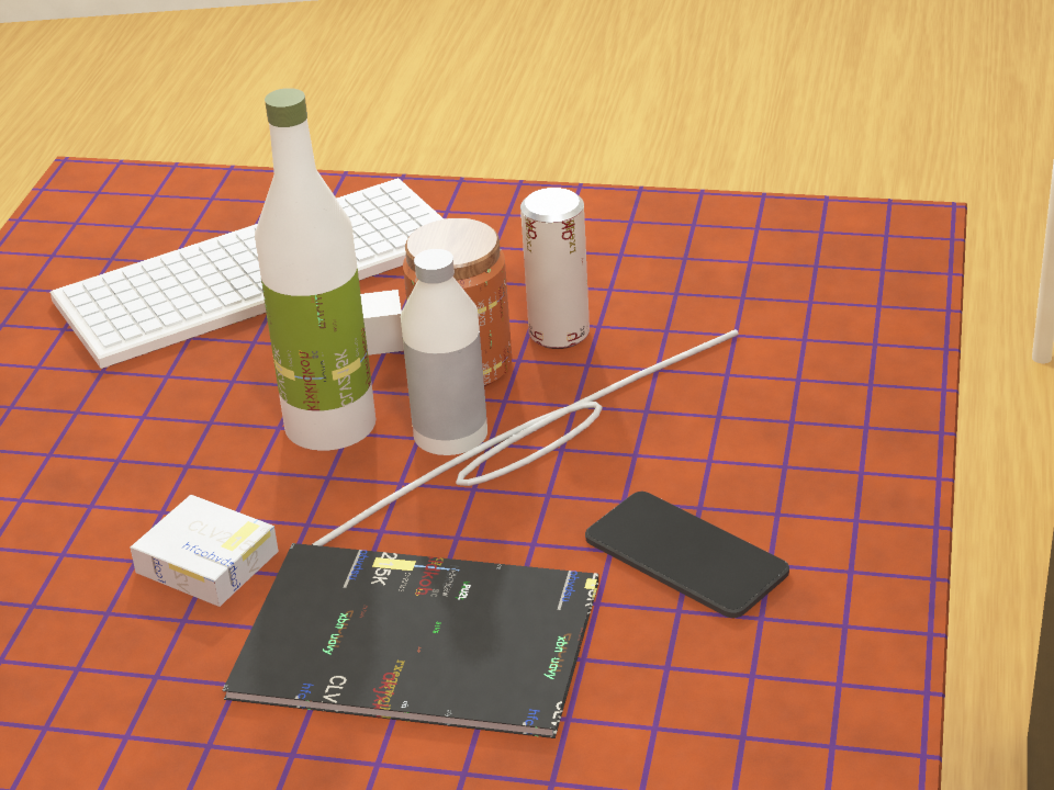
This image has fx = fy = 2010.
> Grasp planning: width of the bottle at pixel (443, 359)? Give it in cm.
It measures about 6 cm.
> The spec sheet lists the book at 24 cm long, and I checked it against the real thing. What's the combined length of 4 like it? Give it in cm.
It works out to 96 cm.
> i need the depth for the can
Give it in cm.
170 cm.
